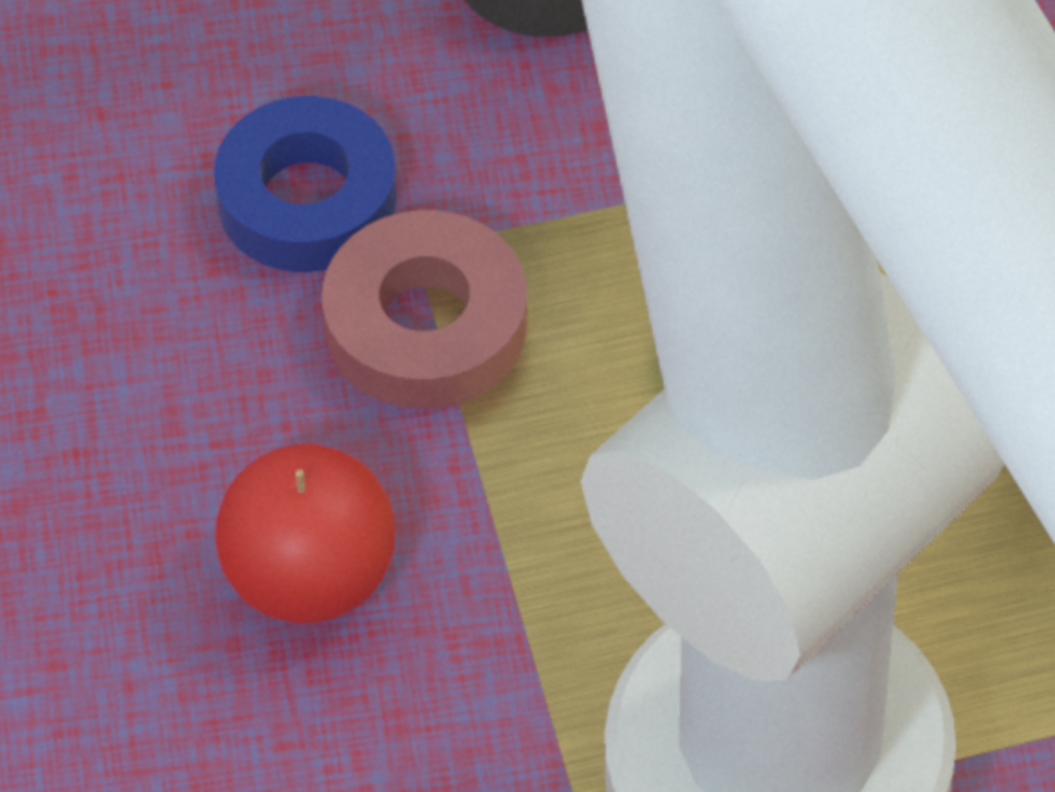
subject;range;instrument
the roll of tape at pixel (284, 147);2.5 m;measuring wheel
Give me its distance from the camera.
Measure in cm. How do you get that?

Distance ≈ 250.0 cm (given)
There's nothing to calculate: the depth is 250.0 cm.
